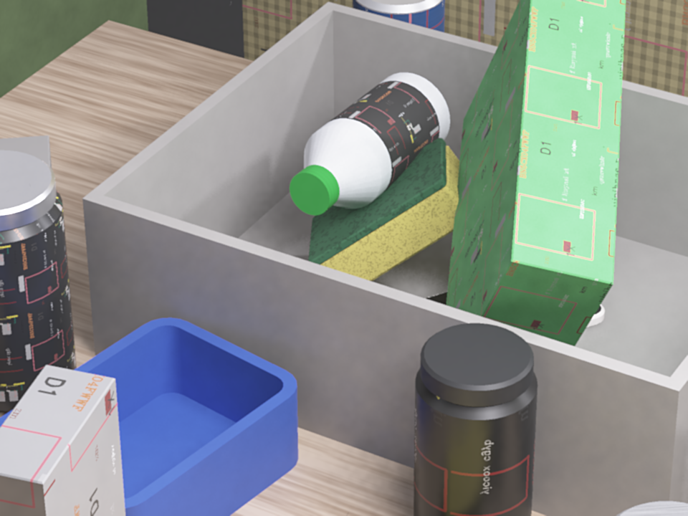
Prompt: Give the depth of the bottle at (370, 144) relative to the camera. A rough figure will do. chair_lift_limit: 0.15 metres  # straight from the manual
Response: 1.5 metres.

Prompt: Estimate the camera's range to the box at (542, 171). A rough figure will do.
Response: 1.4 metres.

